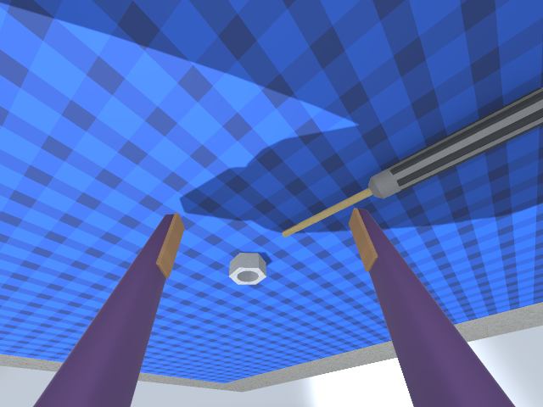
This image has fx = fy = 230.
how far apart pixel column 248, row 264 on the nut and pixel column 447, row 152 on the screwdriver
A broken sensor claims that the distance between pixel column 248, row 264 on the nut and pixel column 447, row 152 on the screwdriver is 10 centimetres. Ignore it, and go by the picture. 10.5 centimetres
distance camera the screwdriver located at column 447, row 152 8.4 centimetres
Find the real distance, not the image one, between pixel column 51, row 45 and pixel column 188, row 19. 3.9 centimetres
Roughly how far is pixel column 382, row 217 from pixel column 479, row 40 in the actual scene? 7.7 centimetres
